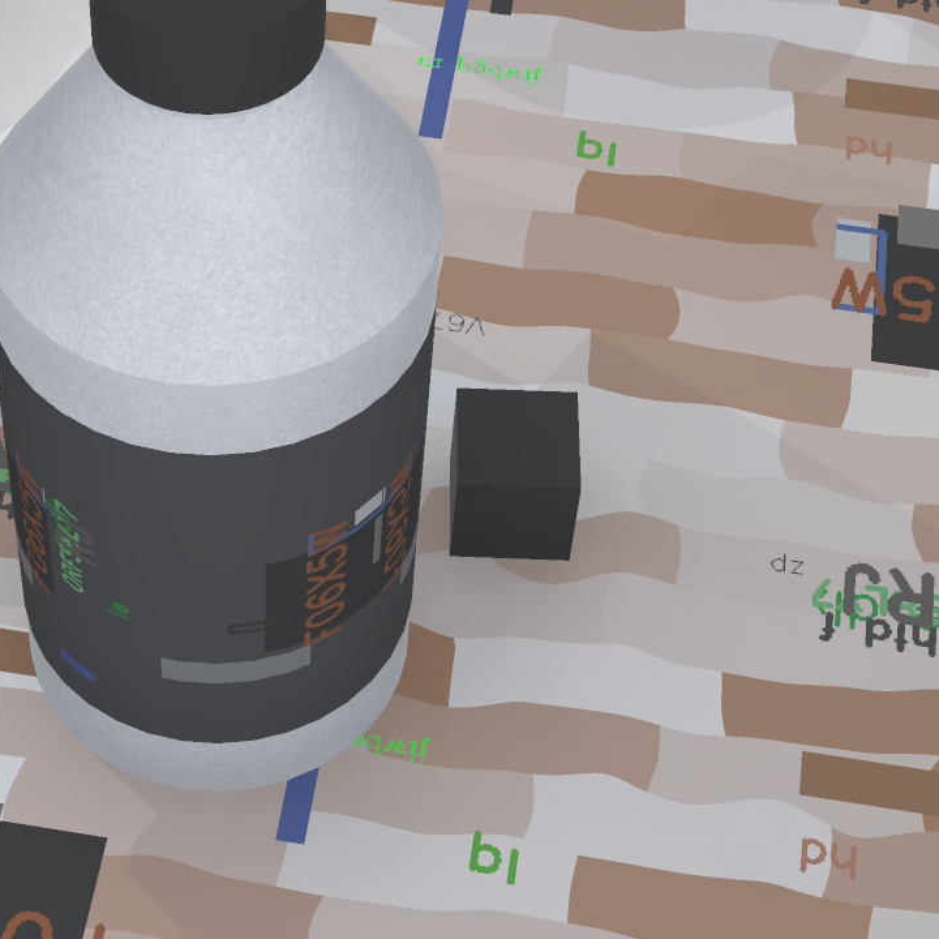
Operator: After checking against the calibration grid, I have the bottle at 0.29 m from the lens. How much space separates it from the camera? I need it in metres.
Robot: 0.29
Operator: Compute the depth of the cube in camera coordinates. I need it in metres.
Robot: 0.371
